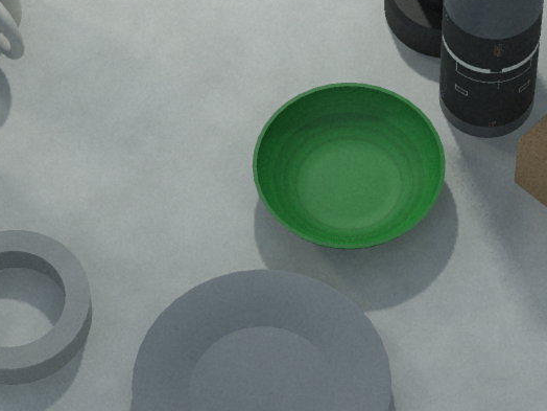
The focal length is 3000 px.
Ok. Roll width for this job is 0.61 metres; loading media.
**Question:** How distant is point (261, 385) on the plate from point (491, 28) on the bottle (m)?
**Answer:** 0.29

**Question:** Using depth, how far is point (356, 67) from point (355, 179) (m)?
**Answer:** 0.1

